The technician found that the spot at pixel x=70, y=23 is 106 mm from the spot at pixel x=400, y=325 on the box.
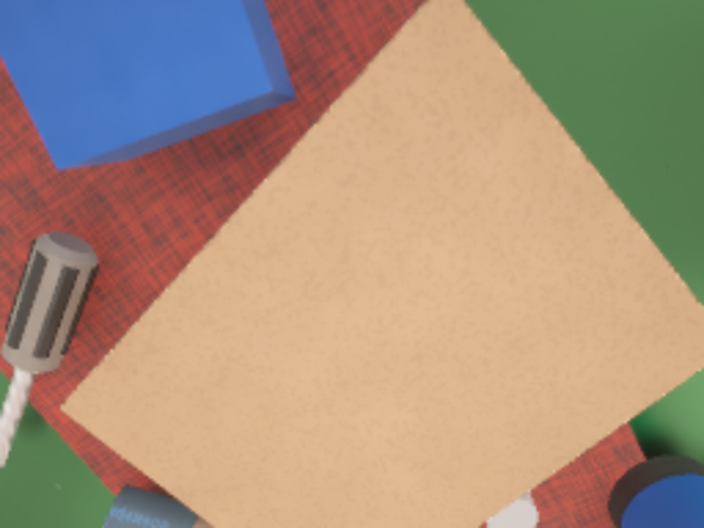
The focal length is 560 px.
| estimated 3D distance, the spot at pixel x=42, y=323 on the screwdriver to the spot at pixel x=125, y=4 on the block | 101 mm |
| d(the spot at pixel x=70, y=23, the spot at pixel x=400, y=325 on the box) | 106 mm |
